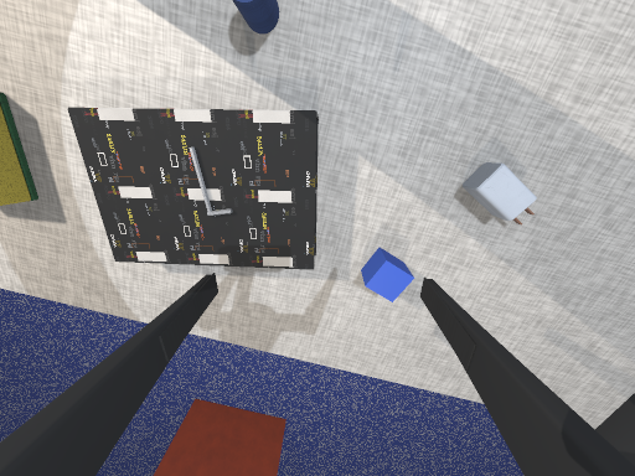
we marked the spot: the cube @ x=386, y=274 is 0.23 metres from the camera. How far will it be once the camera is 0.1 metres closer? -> 0.13 metres
